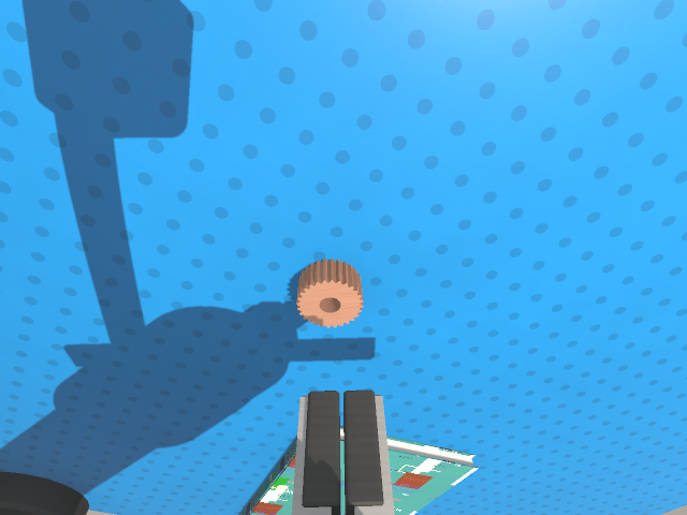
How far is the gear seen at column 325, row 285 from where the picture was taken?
About 6.1 in.
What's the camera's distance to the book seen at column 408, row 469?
About 10.4 in.
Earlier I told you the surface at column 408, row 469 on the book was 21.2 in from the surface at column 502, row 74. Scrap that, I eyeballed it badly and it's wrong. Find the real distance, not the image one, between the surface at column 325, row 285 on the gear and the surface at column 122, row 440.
About 7.5 in.
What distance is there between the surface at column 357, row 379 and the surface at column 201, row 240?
About 4.5 in.
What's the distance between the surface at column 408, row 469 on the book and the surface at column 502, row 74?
About 9.5 in.
